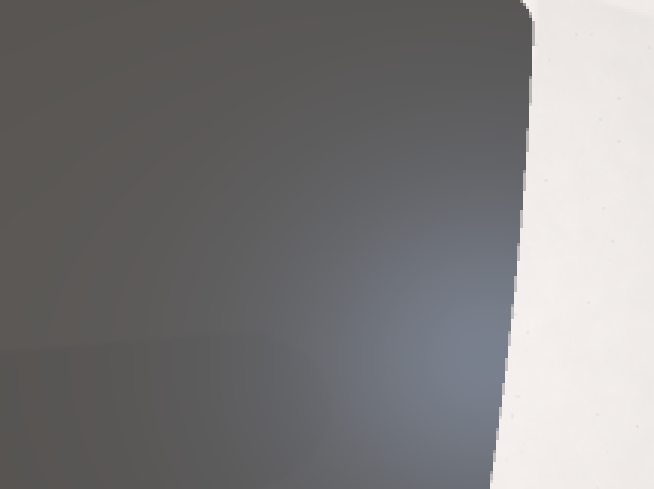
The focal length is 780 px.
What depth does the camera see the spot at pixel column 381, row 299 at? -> About 0.31 m.
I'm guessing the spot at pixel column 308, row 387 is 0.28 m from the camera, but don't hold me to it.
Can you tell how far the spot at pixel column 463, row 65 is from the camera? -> About 0.331 m.
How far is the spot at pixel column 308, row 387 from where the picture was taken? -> About 0.3 m.
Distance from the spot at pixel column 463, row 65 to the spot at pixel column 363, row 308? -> About 0.115 m.
